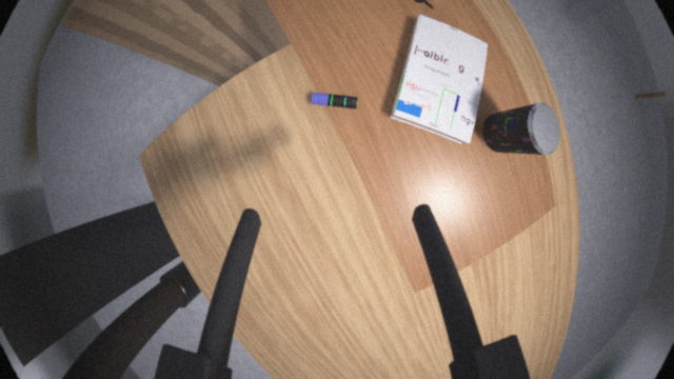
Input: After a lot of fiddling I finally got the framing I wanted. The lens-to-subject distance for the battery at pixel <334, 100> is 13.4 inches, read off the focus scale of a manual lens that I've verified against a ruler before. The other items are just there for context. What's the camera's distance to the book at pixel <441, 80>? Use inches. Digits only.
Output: 12.2
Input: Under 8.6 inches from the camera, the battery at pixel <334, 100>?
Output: no
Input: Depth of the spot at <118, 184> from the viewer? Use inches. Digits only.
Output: 52
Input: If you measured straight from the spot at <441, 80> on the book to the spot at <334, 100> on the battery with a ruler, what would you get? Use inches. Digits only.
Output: 6.9
